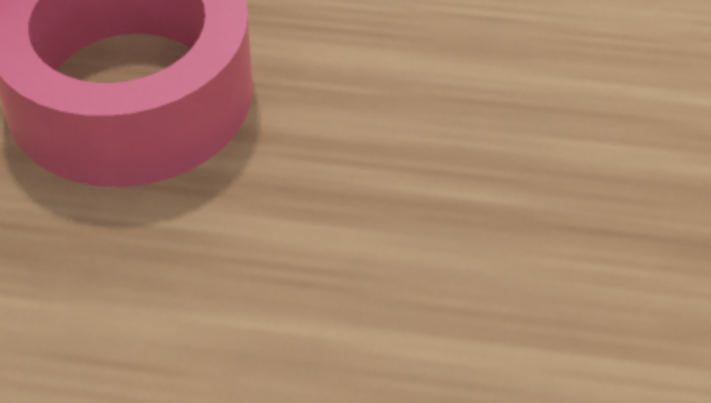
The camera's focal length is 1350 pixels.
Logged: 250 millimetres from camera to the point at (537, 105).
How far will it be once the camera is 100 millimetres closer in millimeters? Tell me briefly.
That would be 150 millimetres.
